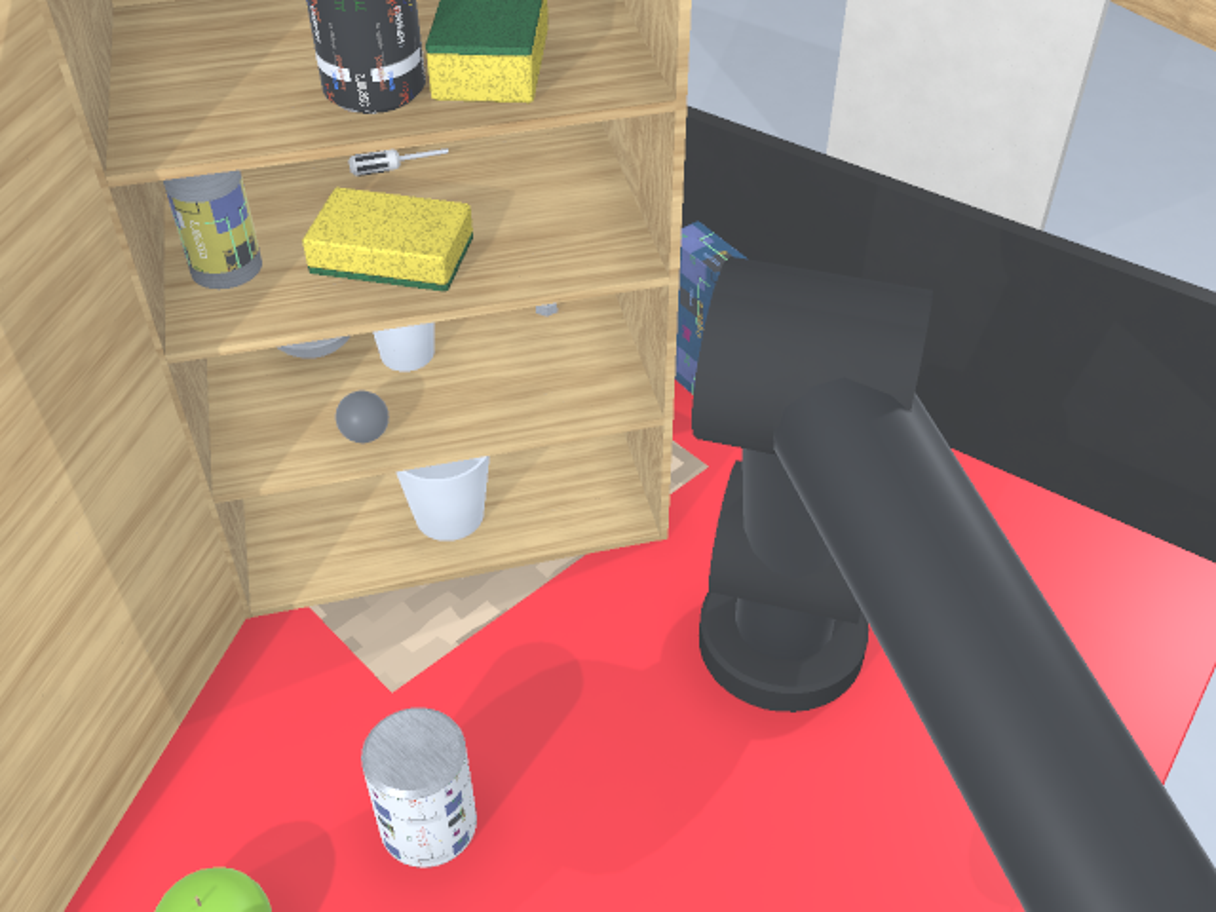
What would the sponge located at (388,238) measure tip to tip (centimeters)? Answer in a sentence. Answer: It's about 11.7 centimeters long.
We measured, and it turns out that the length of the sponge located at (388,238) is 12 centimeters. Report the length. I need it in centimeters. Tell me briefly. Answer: According to the information above, 12 centimeters.
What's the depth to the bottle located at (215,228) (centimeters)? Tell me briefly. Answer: Depth: 95.7 centimeters.
